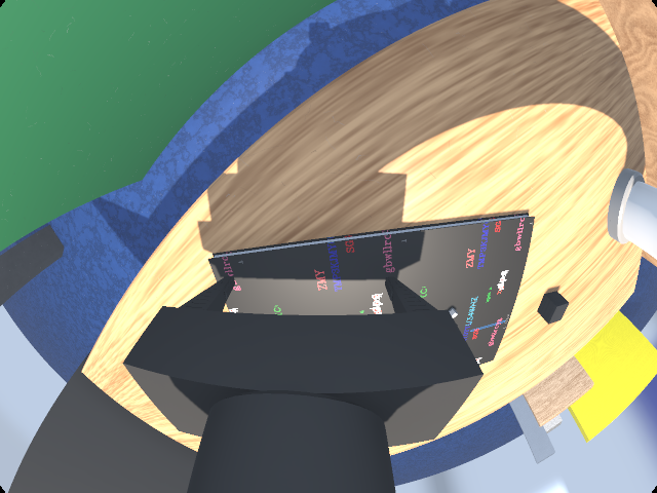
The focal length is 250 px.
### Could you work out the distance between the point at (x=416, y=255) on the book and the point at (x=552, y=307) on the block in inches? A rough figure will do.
7 inches

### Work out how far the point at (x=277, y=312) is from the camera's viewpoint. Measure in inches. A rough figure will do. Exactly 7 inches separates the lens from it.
7 inches

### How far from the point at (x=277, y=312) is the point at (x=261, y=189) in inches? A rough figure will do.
3 inches

